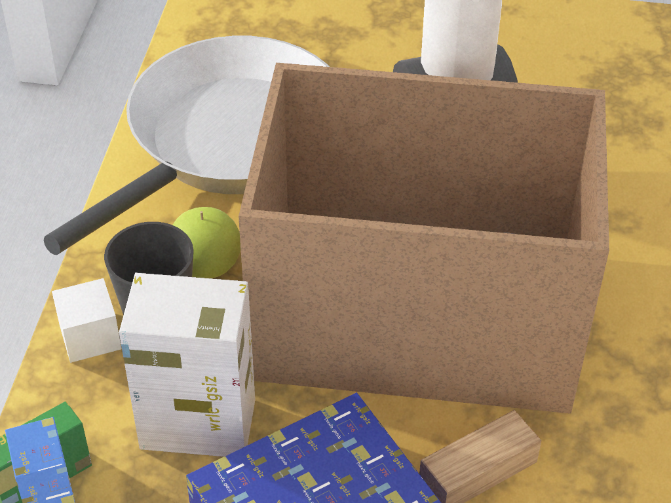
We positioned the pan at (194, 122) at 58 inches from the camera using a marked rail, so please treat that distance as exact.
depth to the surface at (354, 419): 44 inches
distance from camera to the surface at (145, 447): 46 inches
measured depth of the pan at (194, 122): 58 inches
